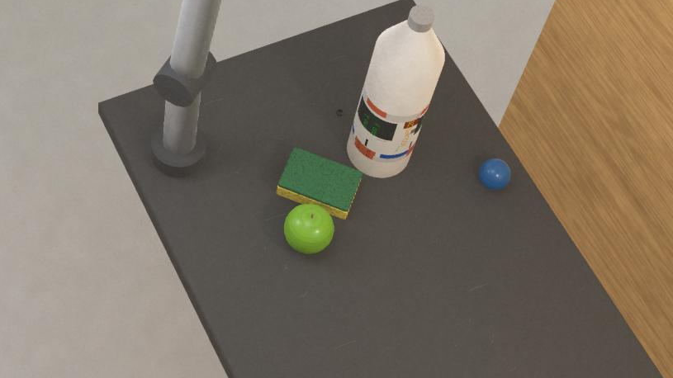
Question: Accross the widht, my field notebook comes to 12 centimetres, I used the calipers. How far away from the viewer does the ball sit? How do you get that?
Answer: True size ≈ 4.1 cm
Edge pixels: (484, 163), (505, 184)
Size in pixels = √((505 − 484)² + (184 − 163)²) = 30 px
Focal length ≈ 1370 px
Distance from the camera = focal length × true size / size in pixels = 1370 × 4.1 / 30 = 187.2 cm
